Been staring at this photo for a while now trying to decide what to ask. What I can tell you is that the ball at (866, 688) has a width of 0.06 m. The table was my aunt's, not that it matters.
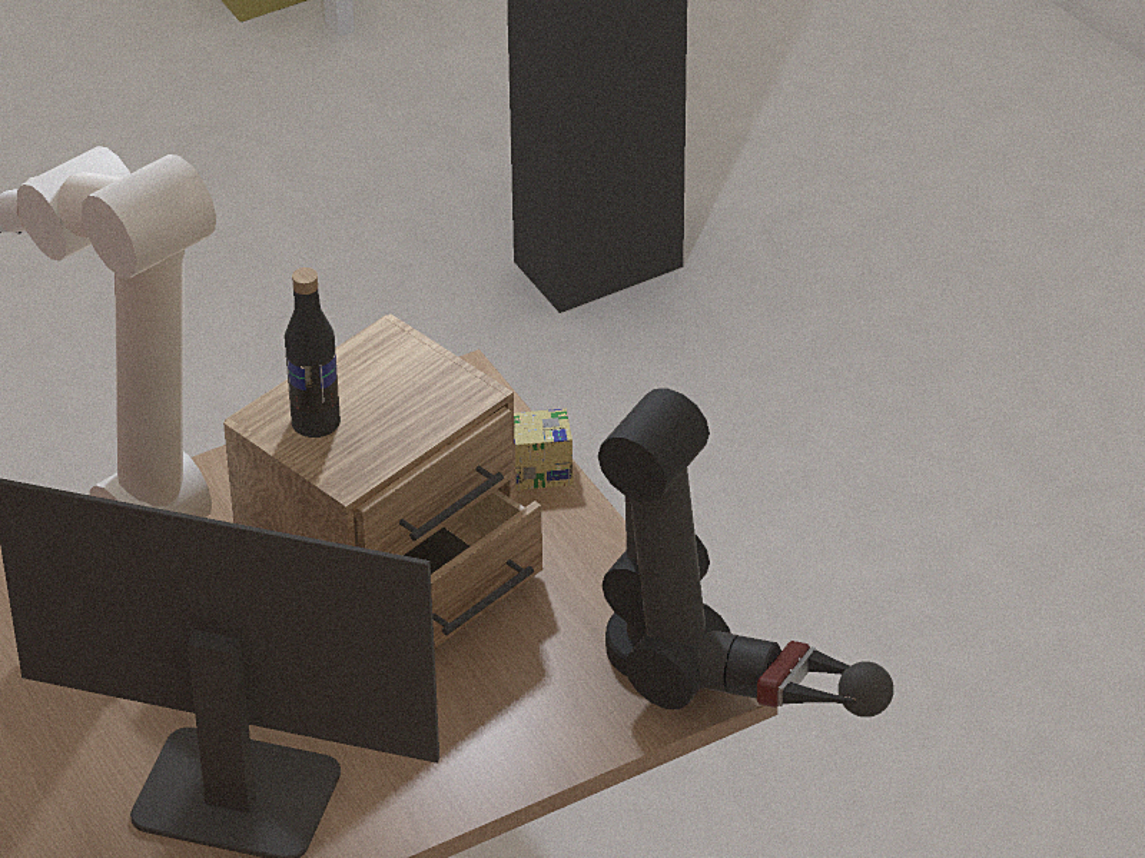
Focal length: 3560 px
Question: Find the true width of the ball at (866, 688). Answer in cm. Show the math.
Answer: Physical size ≈ 6.0 cm (from the question)
There's nothing to calculate: the width is 6.0 cm.
